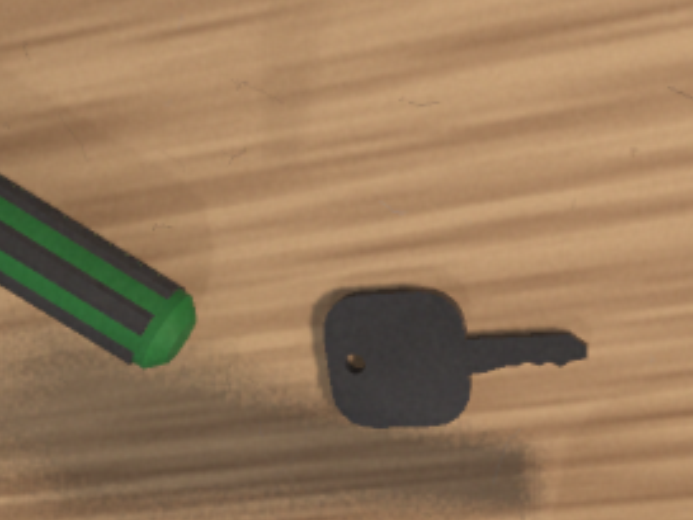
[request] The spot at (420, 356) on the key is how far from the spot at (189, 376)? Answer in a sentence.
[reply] A straight line from the spot at (420, 356) on the key to the spot at (189, 376) would be 48 mm long.
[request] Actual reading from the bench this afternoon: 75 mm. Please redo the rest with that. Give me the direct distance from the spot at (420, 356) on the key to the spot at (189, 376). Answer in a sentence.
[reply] The 3D distance between the spot at (420, 356) on the key and the spot at (189, 376) comes to 75 mm.
